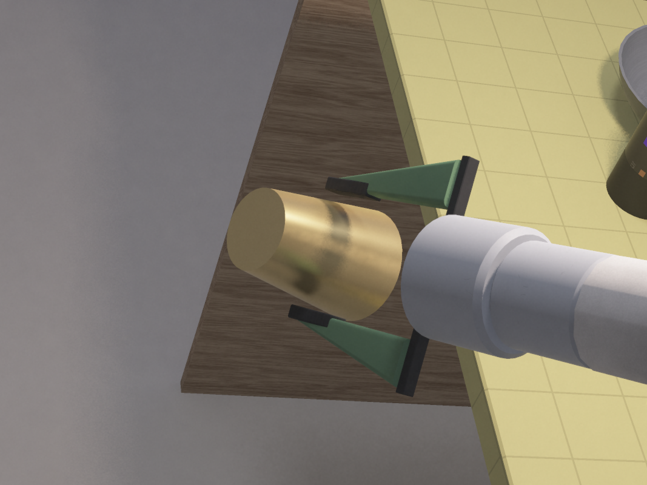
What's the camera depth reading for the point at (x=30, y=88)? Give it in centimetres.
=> 240.5 cm
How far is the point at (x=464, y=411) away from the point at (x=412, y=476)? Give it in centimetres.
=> 16.8 cm
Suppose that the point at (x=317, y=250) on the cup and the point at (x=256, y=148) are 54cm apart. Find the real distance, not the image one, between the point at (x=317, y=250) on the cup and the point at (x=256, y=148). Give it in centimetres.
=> 54 cm
